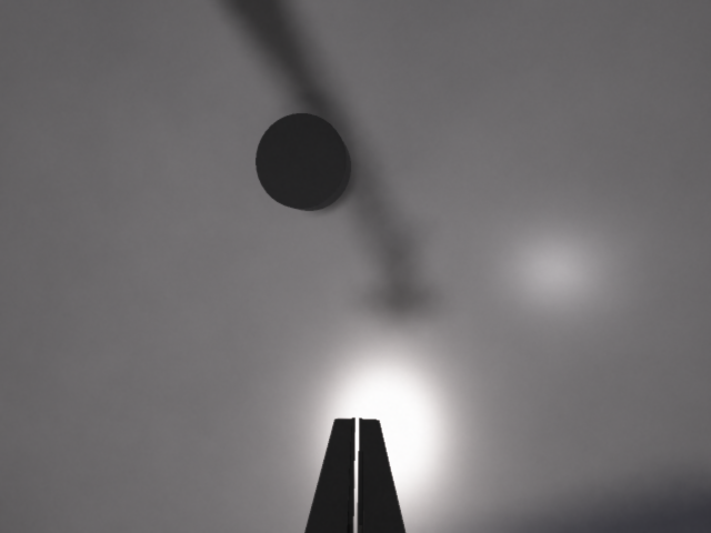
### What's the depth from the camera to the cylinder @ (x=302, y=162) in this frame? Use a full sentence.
The camera is separated from the cylinder @ (x=302, y=162) by 219 mm.

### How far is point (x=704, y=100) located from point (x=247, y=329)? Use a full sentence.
Between point (x=704, y=100) and point (x=247, y=329), the distance is 328 mm.

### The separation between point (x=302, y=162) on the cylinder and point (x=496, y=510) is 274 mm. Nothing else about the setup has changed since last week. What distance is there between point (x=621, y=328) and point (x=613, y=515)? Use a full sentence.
As the crow flies, point (x=621, y=328) to point (x=613, y=515) is 130 mm.

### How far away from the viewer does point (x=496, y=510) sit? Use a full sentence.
The z-distance from the camera to point (x=496, y=510) is 246 mm.

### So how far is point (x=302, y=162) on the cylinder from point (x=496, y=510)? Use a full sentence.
As the crow flies, point (x=302, y=162) on the cylinder to point (x=496, y=510) is 274 mm.

